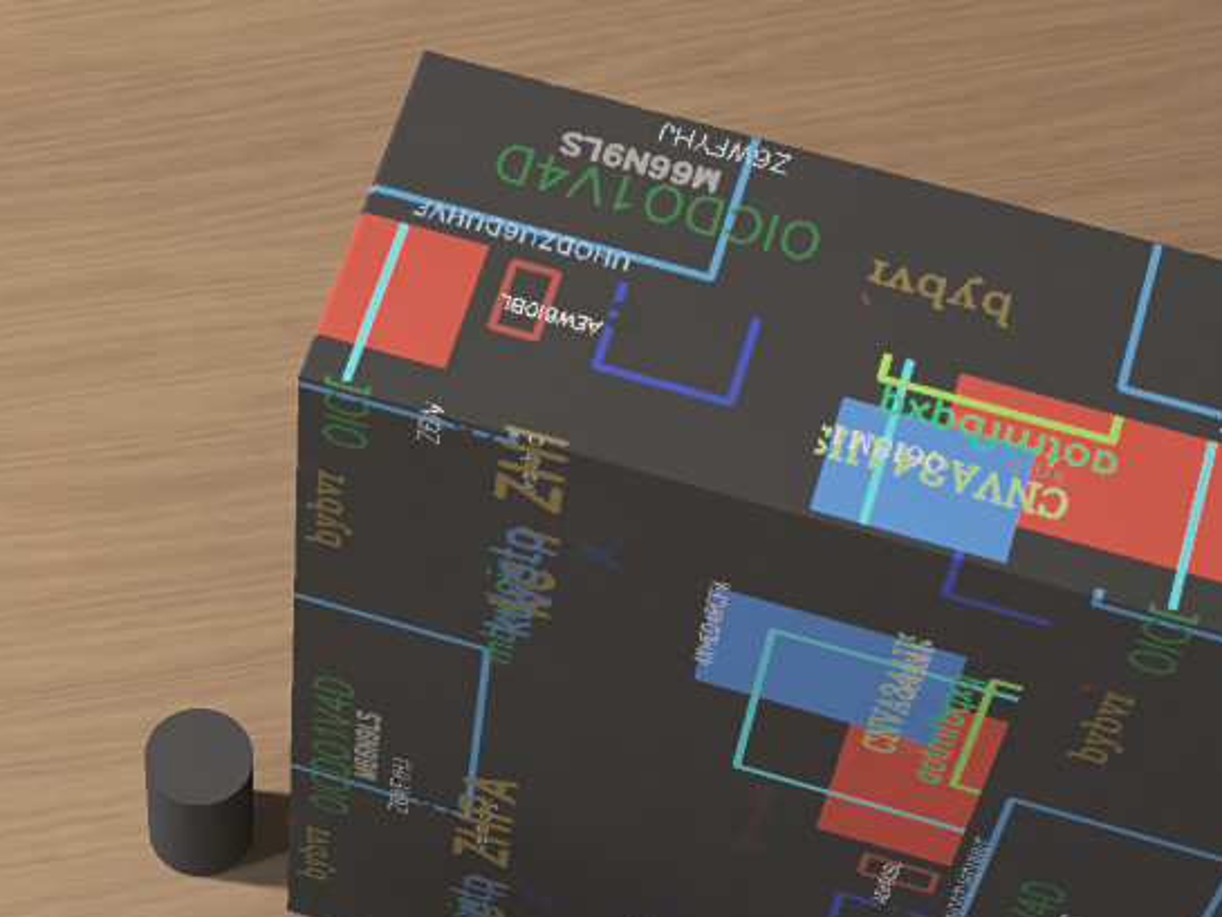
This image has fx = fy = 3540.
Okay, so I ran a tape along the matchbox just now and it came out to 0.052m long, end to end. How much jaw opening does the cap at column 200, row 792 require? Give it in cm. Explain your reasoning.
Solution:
Distance from the camera ≈ 60.8 cm
Endpoints: (146, 792), (252, 792)
Size in the image = 252 - 146 = 106 px
Real size = distance from the camera × size in the image / focal length = 60.8 × 106 / 3540 = 1.8 cm
